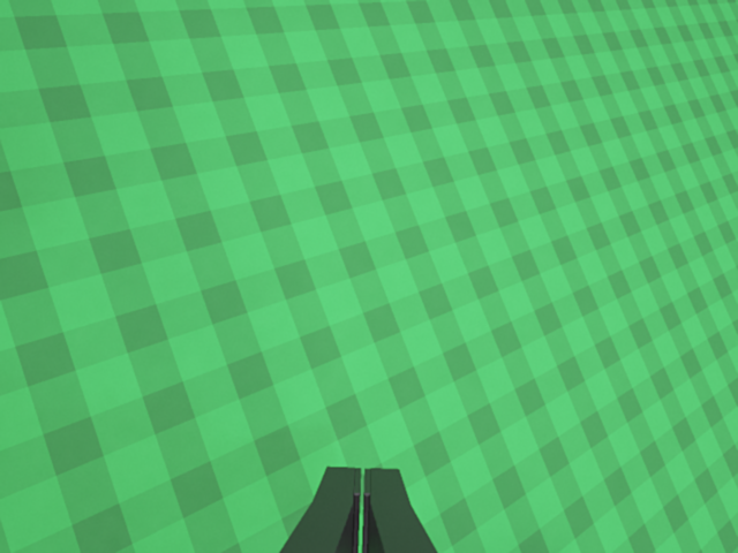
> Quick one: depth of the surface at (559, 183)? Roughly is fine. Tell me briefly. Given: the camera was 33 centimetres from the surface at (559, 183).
33 centimetres, going by the figure you gave.
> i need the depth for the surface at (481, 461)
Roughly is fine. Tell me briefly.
Depth: 26 centimetres.
